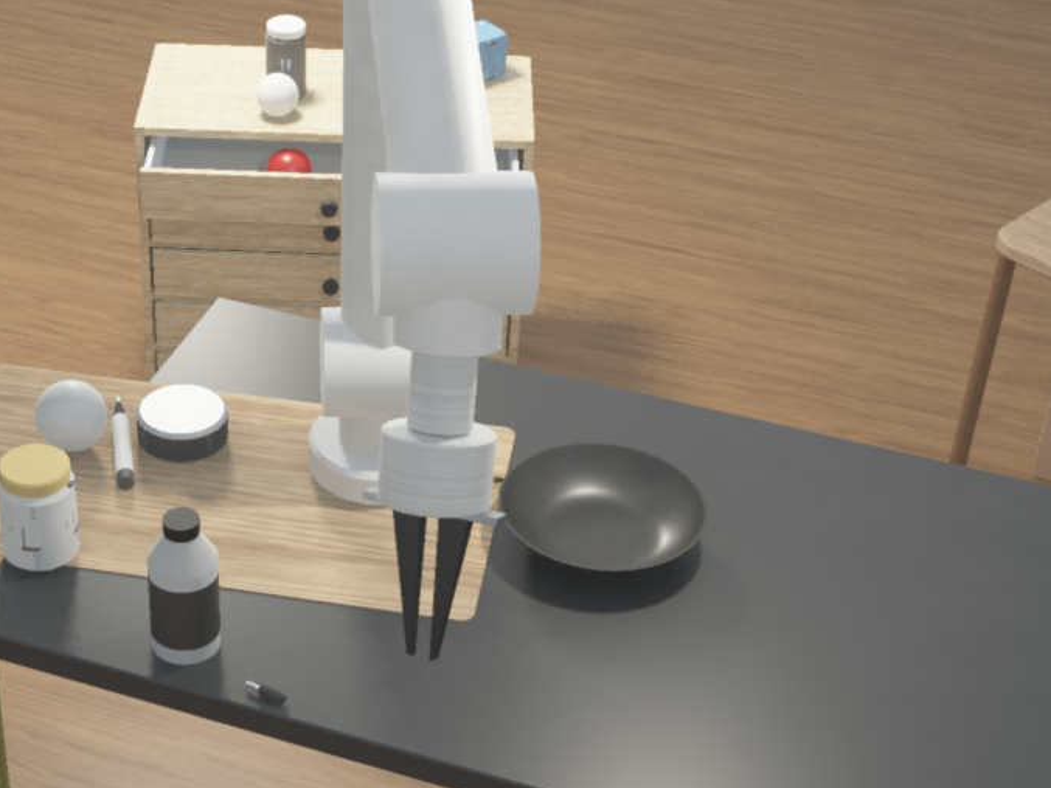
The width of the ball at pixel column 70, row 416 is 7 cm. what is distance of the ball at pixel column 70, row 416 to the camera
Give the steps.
Real span ≈ 7.0 cm (from the question)
Edge pixels: (34, 416), (106, 416)
Span in pixels = 106 - 34 = 72 px
Focal length ≈ 2110 px
Depth = focal length · real span / span in pixels = 2110 · 7.0 / 72 = 205.1 cm
